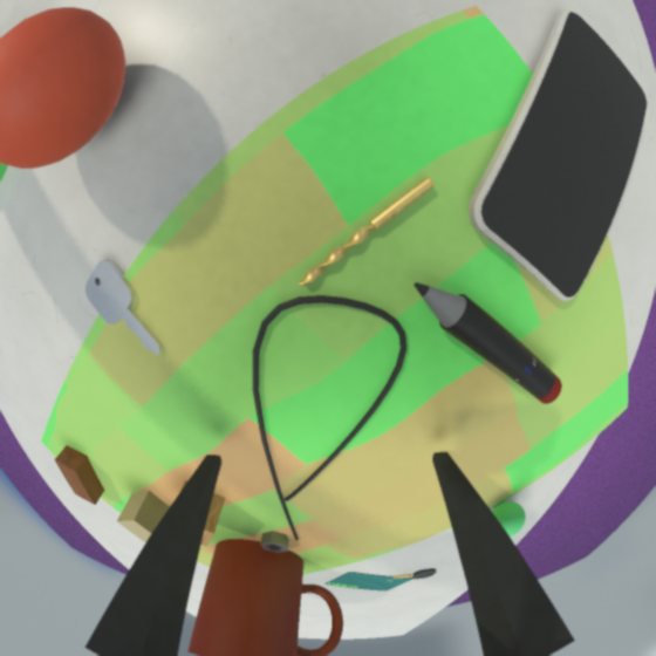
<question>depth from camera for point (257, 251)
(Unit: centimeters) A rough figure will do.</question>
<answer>Roughly 11 cm</answer>
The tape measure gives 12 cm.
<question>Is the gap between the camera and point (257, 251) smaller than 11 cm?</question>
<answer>No</answer>
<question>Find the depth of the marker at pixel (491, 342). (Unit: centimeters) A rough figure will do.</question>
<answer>Roughly 11 cm</answer>
